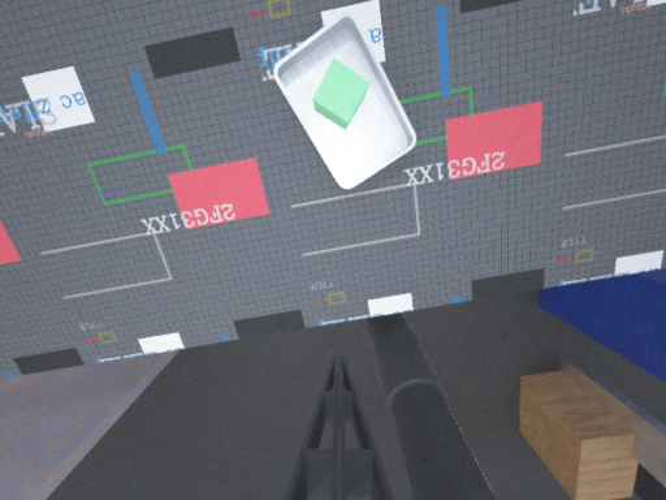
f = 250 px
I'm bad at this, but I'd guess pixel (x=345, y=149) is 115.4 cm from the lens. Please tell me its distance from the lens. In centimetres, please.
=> About 28.7 centimeters
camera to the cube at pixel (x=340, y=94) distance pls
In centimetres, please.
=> About 23.7 centimeters
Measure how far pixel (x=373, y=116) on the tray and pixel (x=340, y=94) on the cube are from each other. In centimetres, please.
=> About 5.6 centimeters
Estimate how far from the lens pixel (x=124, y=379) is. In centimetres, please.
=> About 93.2 centimeters
